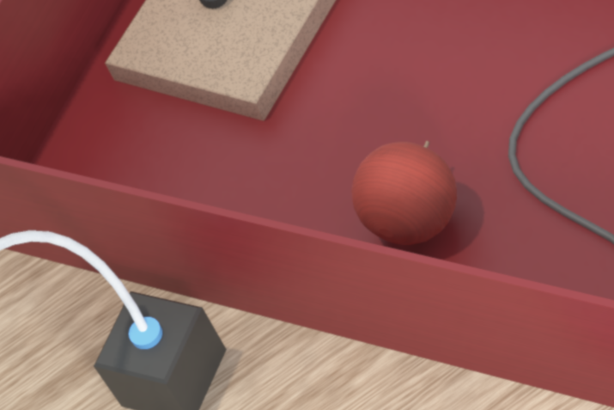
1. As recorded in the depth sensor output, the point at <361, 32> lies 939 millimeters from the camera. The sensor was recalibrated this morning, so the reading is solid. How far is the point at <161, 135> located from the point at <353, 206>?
116 millimeters
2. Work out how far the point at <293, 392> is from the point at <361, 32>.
204 millimeters
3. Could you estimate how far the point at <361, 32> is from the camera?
939 millimeters
